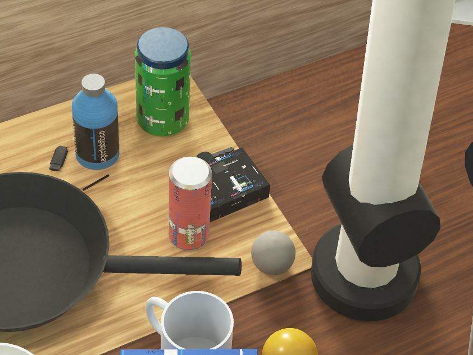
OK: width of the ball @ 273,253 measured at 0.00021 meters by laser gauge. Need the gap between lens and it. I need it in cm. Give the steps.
0.00021 meters can't be right, so I'll go by the picture.
True span ≈ 5.5 cm
Edge pixels: (251, 252), (295, 252)
Span in the image = 295 − 251 = 44 px
Focal length ≈ 1180 px
Depth = focal length × true span / span in the image = 1180 × 5.5 / 44 = 147.5 cm
